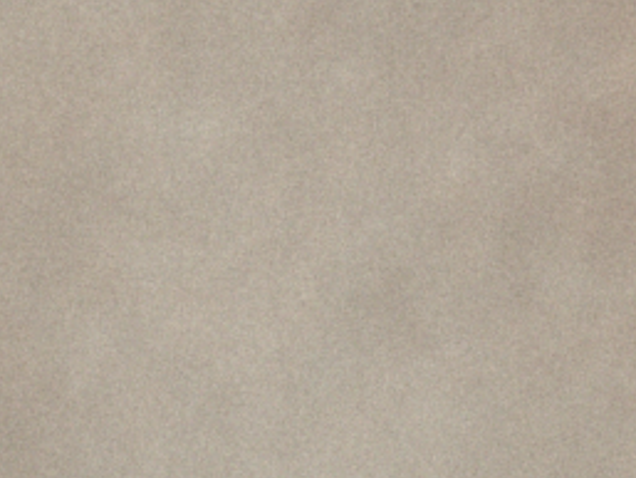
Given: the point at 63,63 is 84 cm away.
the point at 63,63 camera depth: 84 cm
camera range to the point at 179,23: 86 cm
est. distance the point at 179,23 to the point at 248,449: 13 cm
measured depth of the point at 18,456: 87 cm
